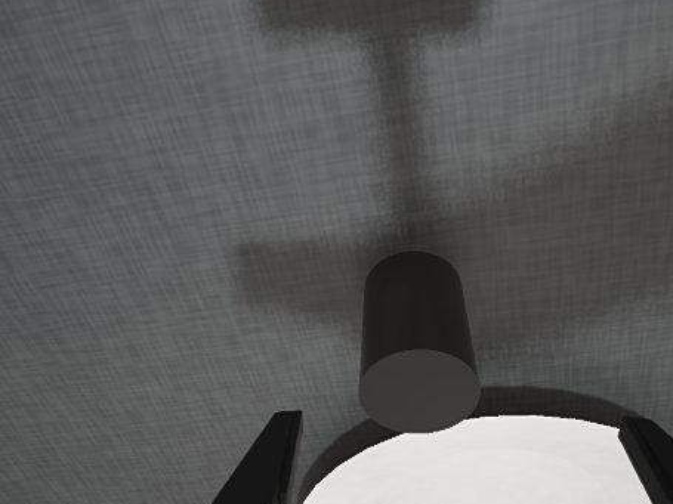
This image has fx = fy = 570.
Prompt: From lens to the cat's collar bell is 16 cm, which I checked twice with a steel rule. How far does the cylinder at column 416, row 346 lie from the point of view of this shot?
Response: 18.9 cm

